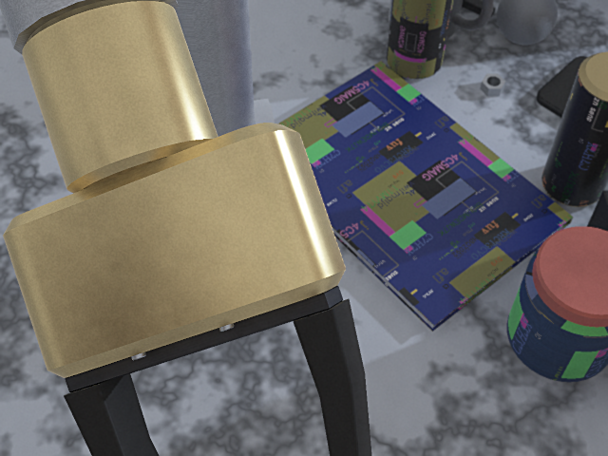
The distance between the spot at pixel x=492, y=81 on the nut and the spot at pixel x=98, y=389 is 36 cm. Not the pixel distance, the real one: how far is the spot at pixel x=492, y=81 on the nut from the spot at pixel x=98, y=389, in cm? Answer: It comes to 36 cm.
